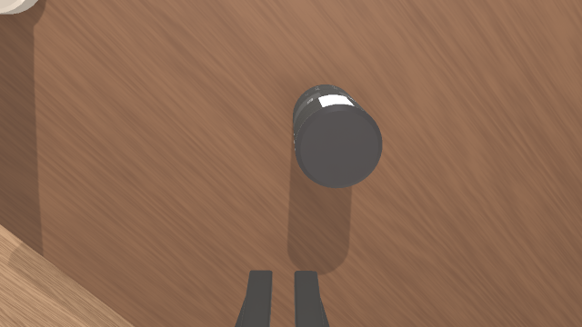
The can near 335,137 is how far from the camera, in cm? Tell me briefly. 27.9 cm.
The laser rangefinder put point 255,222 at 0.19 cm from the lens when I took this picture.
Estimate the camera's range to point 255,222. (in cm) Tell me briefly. I think there's been a mix-up: it looks like 43.7 cm, not 0.19 cm.
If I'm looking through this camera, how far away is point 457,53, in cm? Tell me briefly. 37.8 cm, roughly.
